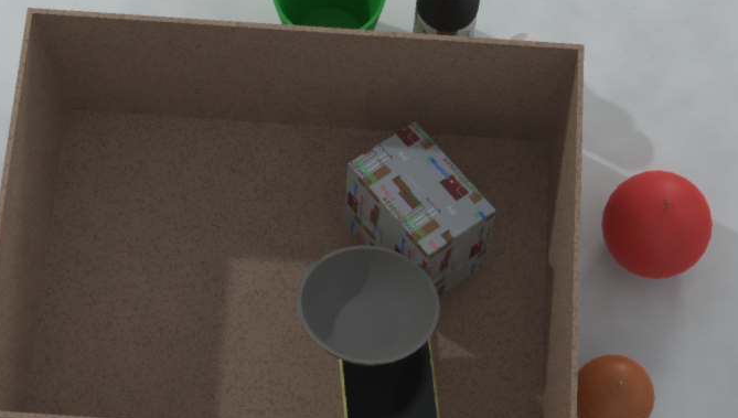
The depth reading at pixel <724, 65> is 138 centimetres.
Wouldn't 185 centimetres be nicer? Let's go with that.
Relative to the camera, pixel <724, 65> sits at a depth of 138 centimetres.
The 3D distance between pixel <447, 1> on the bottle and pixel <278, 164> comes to 19 centimetres.
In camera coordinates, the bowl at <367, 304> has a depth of 124 centimetres.
